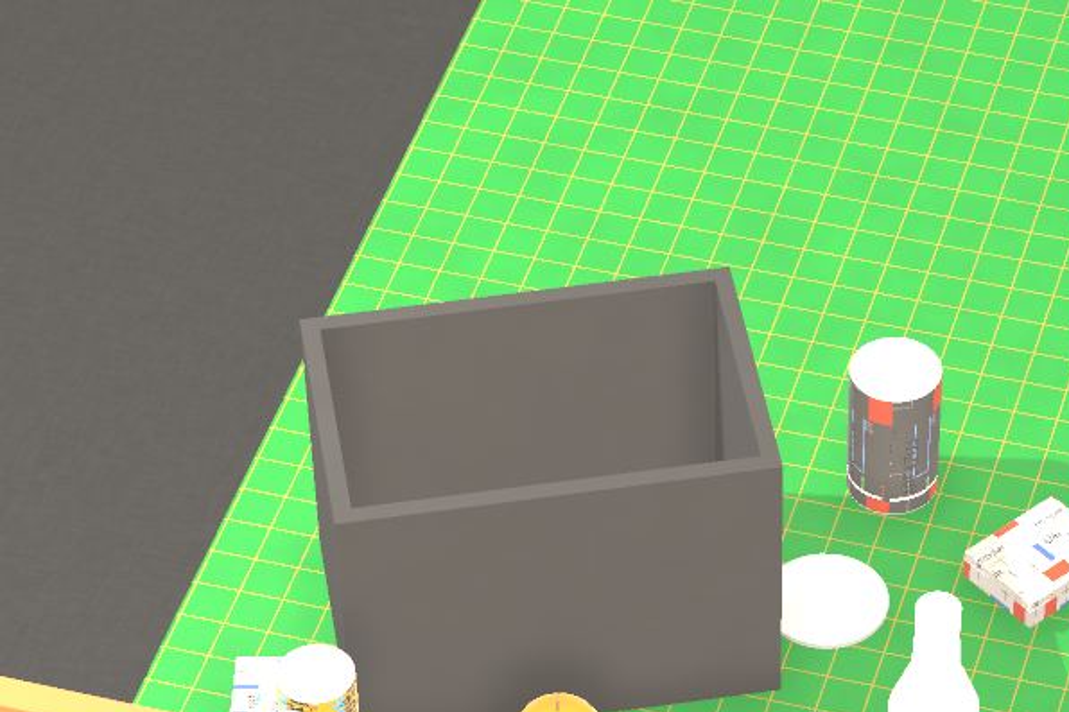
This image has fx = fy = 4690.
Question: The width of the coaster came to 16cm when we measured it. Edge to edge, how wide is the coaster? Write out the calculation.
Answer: Physical span: about 16.0 cm (as stated)
So the width is 16.0 cm.
